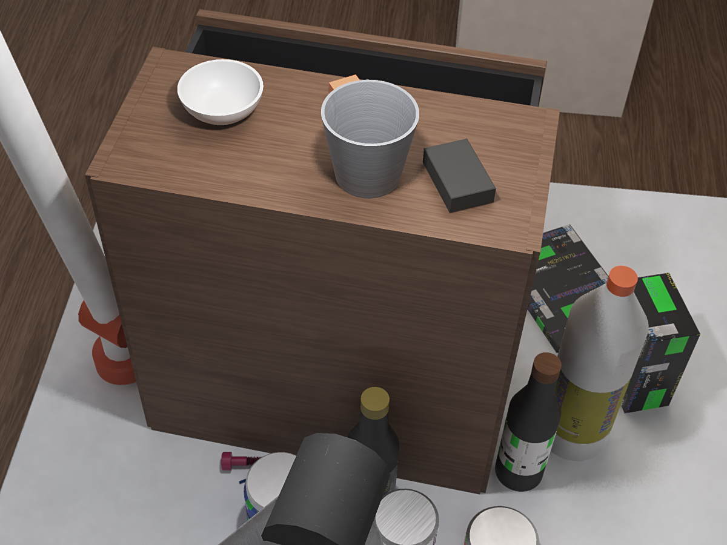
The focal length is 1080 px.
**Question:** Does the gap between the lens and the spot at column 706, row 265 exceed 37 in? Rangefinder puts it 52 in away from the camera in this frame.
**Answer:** yes

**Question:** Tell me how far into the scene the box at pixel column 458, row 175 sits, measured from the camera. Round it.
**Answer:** approximately 33 in

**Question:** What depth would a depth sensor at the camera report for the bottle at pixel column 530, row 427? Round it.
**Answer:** approximately 40 in

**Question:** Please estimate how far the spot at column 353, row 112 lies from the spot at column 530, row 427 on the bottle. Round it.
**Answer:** approximately 14 in

